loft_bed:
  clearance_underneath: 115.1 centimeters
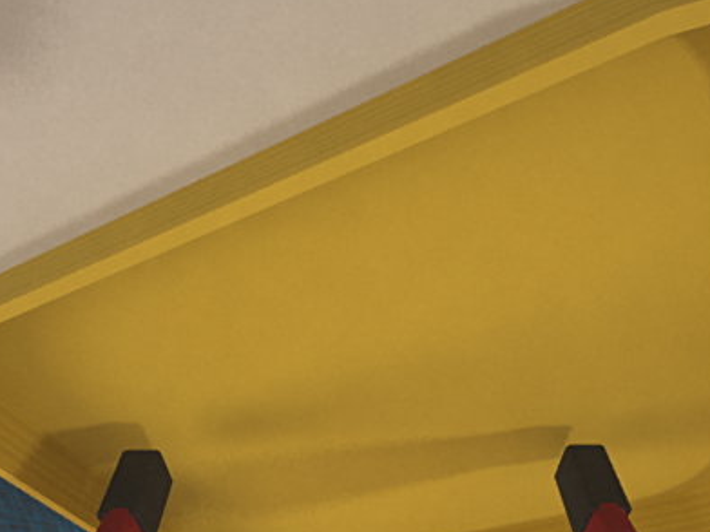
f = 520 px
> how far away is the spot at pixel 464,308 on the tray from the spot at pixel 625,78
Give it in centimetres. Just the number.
4.6
